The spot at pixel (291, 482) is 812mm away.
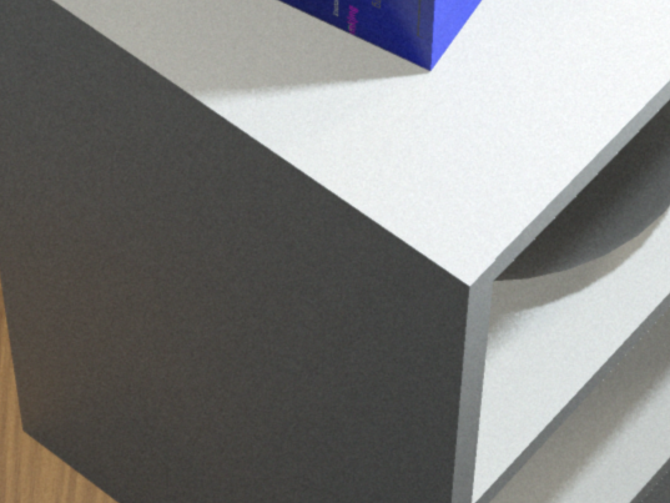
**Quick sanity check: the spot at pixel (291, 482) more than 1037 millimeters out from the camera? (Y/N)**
N

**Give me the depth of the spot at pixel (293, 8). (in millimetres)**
717

